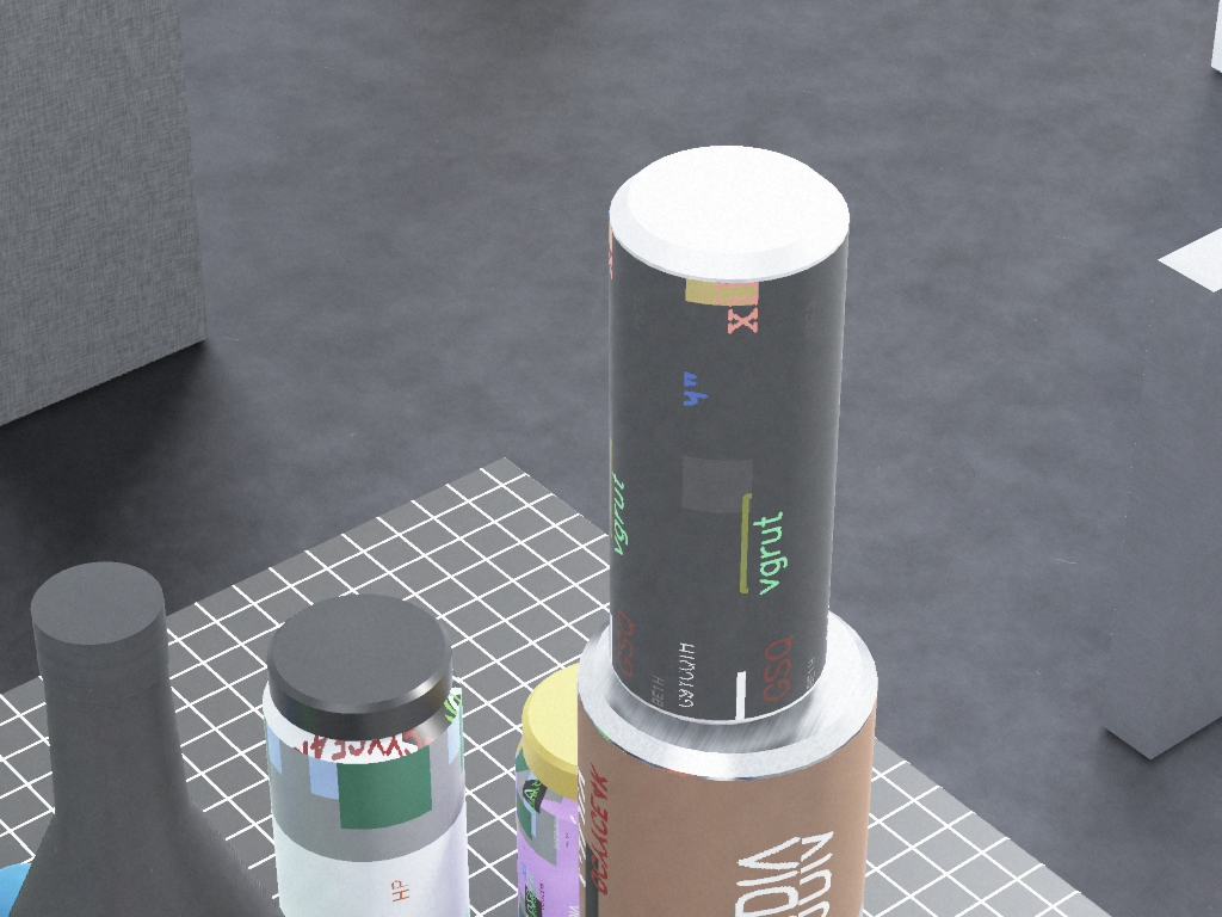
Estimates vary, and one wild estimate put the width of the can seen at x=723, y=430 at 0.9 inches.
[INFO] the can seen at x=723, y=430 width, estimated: 2 inches.
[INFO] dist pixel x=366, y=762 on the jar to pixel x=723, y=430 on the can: 11.7 inches.
